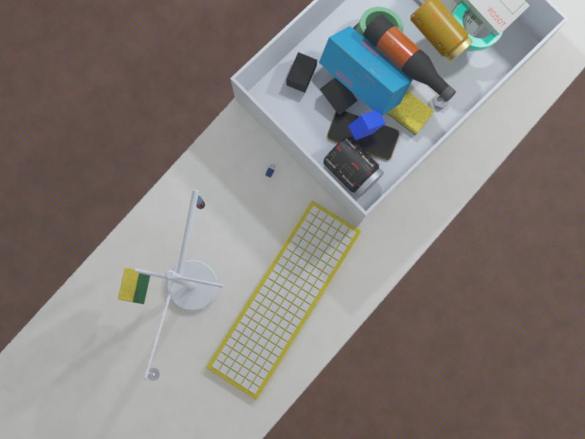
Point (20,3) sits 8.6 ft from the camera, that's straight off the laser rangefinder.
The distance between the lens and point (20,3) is 8.6 ft.
